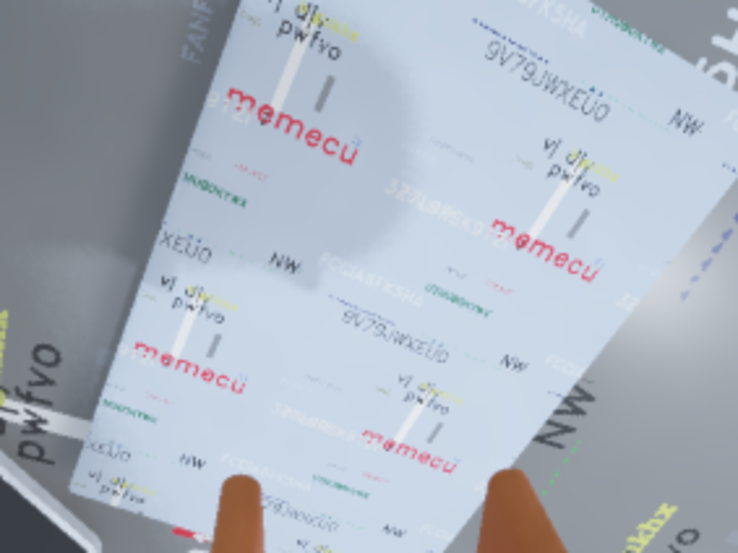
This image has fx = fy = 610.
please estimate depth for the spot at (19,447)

Around 7.6 inches.

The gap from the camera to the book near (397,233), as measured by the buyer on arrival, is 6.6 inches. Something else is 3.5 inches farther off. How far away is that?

It works out to 10.1 inches.

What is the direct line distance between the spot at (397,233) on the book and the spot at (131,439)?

It comes to 4.2 inches.

